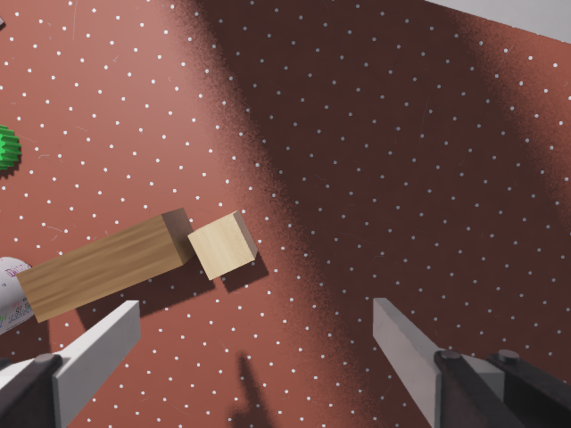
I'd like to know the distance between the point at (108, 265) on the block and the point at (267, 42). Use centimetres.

Straight line: 18.8 cm.

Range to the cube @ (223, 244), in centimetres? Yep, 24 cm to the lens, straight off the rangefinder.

24 cm, going by the figure you gave.

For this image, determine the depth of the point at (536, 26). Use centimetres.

Depth: 84.3 cm.

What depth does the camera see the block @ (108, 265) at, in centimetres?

That's 22.1 cm.

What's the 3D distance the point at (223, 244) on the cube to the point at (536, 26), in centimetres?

Straight line: 95.1 cm.

